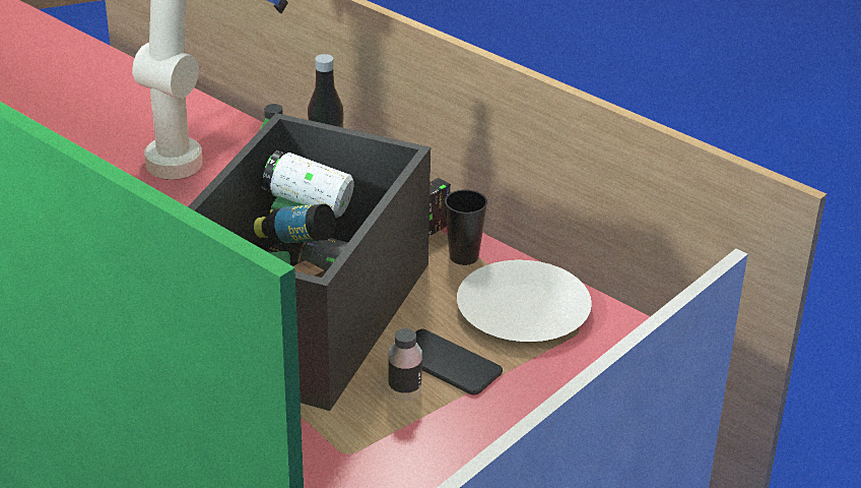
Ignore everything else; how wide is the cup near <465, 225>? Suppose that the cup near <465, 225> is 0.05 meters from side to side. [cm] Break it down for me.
Physical size ≈ 5.0 cm (your figure)
Answer: 5.0 cm
